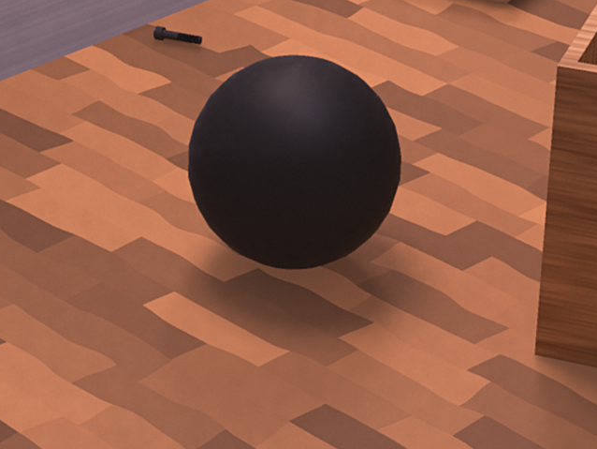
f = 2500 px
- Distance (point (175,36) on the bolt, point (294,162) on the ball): 17.9 centimeters
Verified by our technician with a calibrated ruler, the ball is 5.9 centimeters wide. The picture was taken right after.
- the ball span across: 5.9 centimeters
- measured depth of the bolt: 84.5 centimeters
